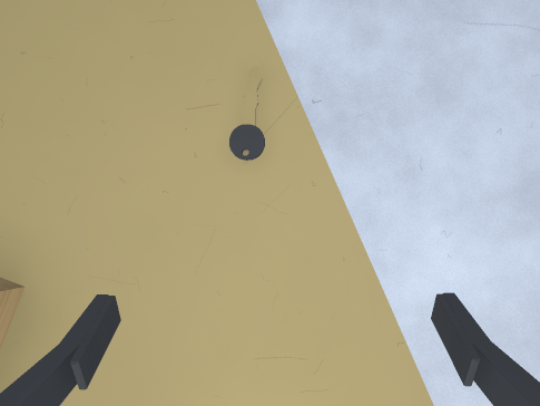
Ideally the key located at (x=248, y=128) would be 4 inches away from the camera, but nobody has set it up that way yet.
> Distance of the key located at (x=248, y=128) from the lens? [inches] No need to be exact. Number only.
8
